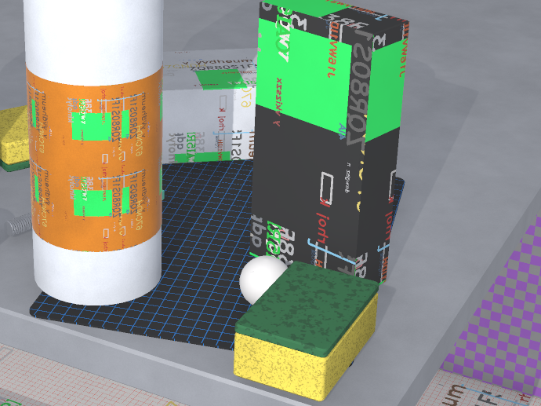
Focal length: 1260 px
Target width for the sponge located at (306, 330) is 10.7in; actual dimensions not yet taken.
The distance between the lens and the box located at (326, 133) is 31.9in.
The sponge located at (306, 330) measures 3in across.
